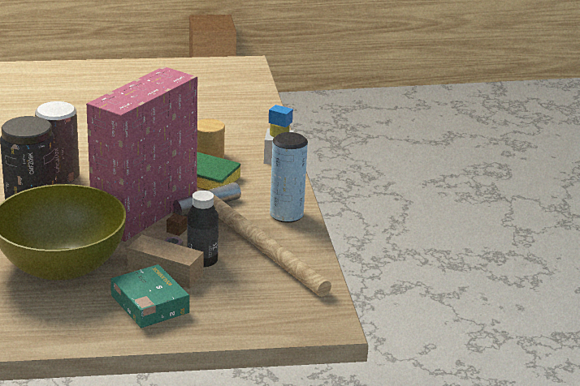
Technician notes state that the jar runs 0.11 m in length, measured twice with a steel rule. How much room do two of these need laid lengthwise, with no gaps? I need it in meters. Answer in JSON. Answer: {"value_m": 0.22}
